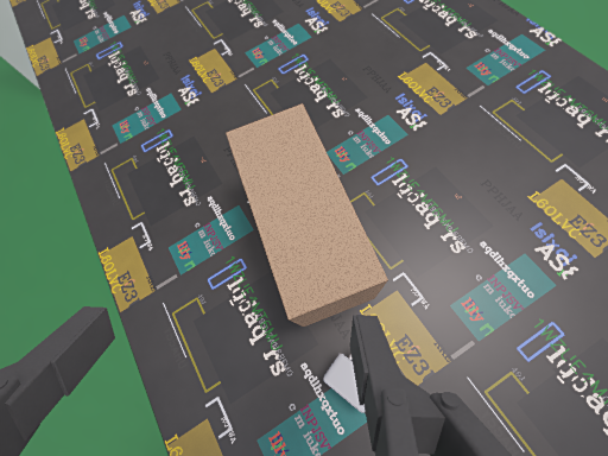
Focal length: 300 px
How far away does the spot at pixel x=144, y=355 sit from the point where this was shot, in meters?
Looks like 0.27 m.

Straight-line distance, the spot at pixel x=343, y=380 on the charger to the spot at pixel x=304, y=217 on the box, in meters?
Straight line: 0.125 m.

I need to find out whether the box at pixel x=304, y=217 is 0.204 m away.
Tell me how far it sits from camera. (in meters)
0.208 m from the camera.

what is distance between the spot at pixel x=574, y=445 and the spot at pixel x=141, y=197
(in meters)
I get 0.428 m.

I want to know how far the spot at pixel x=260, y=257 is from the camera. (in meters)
The camera is 0.29 m from the spot at pixel x=260, y=257.

